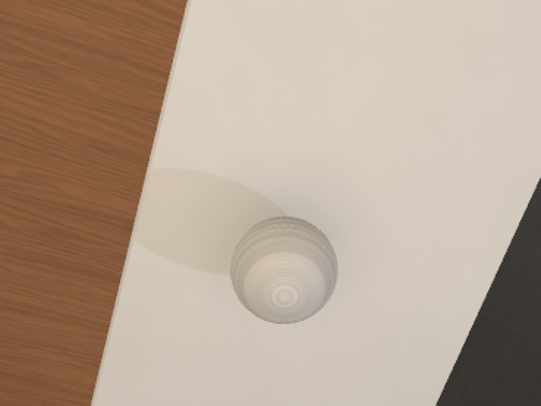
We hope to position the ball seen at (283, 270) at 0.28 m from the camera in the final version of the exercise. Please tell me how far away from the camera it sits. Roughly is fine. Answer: 0.27 m
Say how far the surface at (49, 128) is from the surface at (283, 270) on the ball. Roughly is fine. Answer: 1.06 m
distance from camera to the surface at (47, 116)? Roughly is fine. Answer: 1.2 m
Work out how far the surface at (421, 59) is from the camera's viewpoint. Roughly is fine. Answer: 0.29 m
